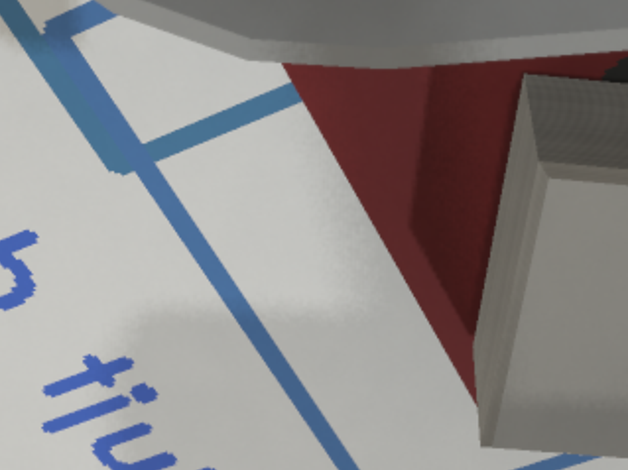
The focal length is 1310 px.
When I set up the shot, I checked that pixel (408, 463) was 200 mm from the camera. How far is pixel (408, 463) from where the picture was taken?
Relative to the camera, pixel (408, 463) sits at a depth of 200 mm.
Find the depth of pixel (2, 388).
Pixel (2, 388) has a depth from the camera of 195 mm.
